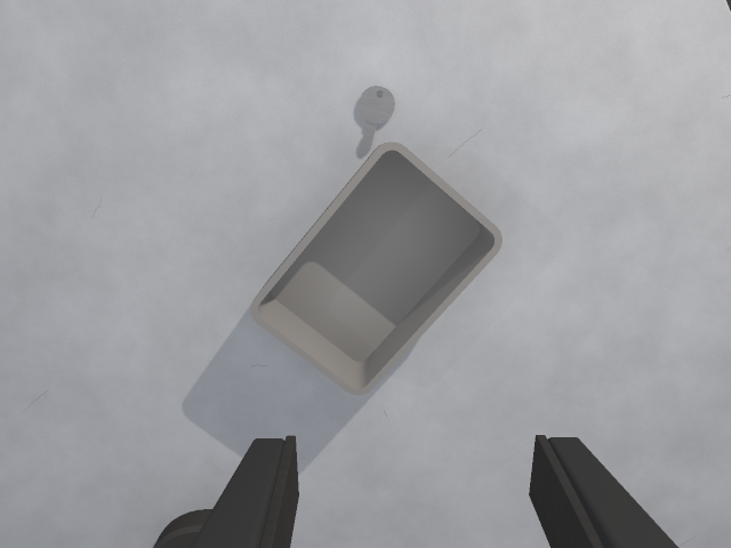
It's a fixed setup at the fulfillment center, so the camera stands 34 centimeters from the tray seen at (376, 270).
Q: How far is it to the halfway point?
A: 17 centimeters
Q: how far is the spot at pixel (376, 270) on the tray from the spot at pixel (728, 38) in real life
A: 25.2 centimeters
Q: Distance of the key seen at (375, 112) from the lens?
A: 31.6 centimeters
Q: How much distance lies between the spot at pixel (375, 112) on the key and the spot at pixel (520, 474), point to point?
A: 27.6 centimeters
